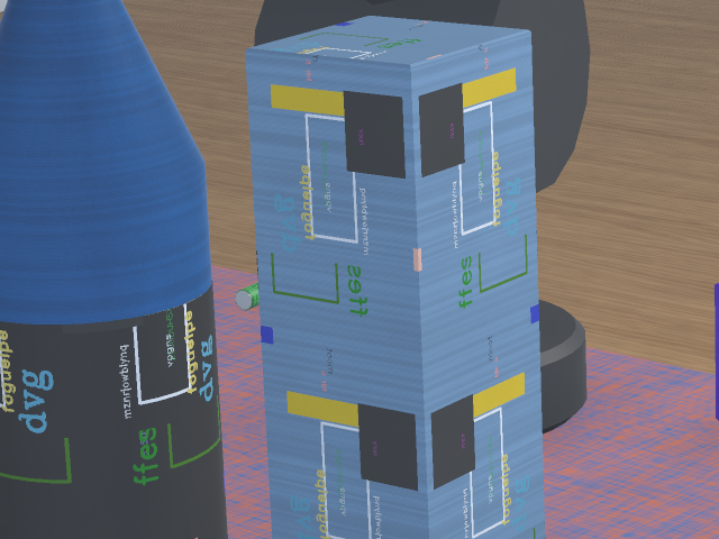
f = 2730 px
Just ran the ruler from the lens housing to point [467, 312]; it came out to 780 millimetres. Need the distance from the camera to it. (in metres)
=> 0.78
